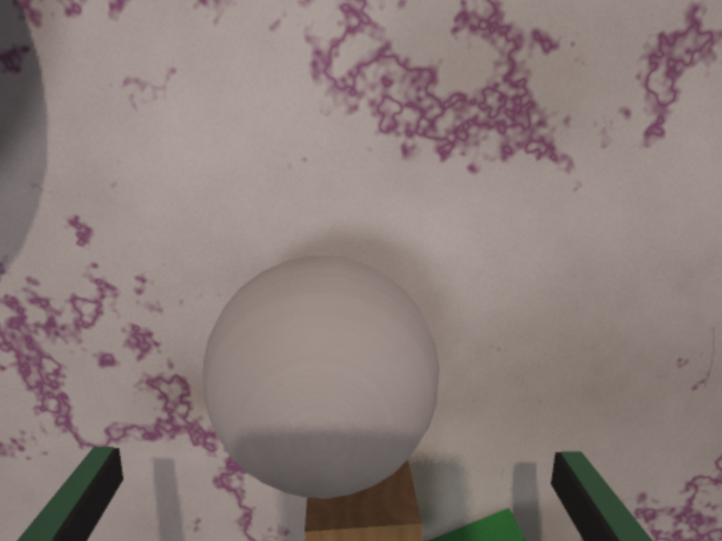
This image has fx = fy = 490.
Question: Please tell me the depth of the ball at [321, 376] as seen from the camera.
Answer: 94 millimetres.

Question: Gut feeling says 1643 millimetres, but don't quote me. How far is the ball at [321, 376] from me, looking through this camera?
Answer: 94 millimetres.

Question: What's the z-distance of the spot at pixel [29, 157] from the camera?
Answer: 130 millimetres.

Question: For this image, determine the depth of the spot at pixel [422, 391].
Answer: 105 millimetres.

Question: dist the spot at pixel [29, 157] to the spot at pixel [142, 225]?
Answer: 35 millimetres.

